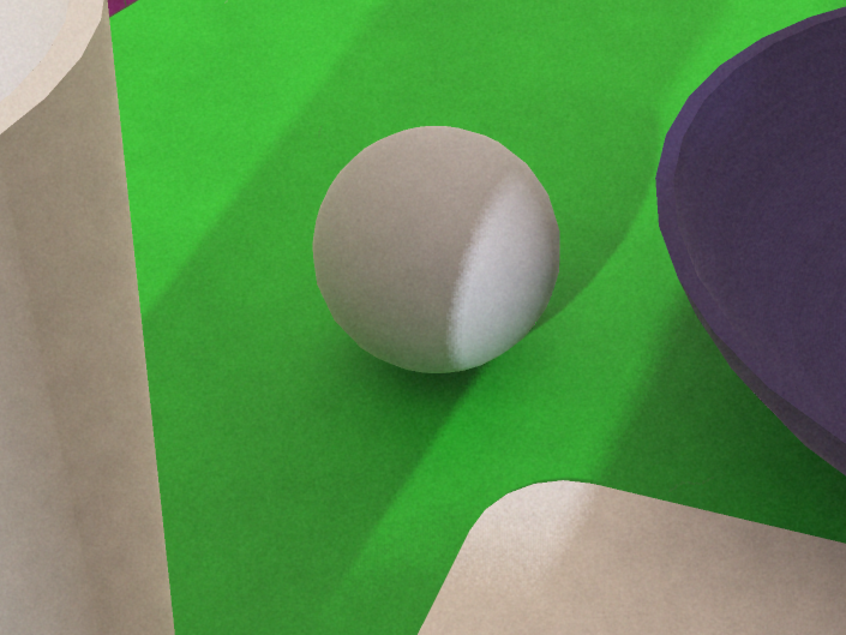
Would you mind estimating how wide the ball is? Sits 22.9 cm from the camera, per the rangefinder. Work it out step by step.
Distance from the camera = 22.9 cm (your figure)
Endpoints: (313, 249), (559, 249)
Apparent span = 559 - 313 = 246 px
Focal length ~ 1410 px
Actual span = distance from the camera * apparent span / focal length = 22.9 * 246 / 1410 = 4.0 cm
